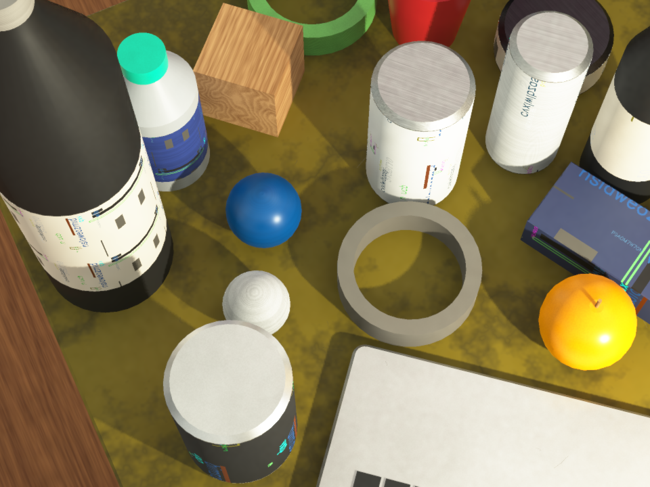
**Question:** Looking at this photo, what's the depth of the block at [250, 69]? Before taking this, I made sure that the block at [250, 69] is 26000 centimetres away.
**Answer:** I think there's been a mix-up: it looks like 81.6 centimetres, not 26000 centimetres.

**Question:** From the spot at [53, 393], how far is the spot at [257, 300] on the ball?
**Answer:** 85.5 centimetres

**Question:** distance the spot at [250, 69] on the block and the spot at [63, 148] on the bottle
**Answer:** 24 centimetres

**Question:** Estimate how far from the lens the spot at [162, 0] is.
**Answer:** 91.1 centimetres

